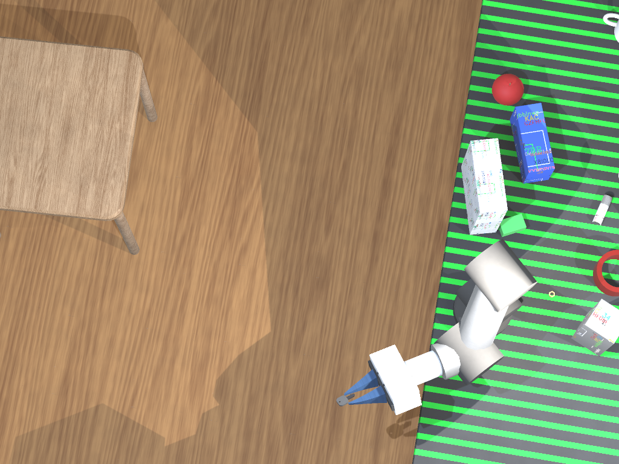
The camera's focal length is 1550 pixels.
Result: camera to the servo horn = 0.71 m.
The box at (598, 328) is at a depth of 3.36 m.
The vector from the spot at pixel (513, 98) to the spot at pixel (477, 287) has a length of 0.64 m.
